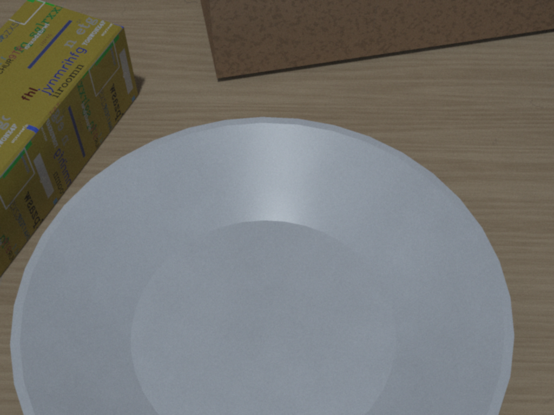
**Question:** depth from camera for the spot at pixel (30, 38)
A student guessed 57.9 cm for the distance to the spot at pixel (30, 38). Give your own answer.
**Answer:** 32.2 cm.

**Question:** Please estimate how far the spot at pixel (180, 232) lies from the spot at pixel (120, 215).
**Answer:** Around 2.3 cm.

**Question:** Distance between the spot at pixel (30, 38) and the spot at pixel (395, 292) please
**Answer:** Around 16.9 cm, point to point.

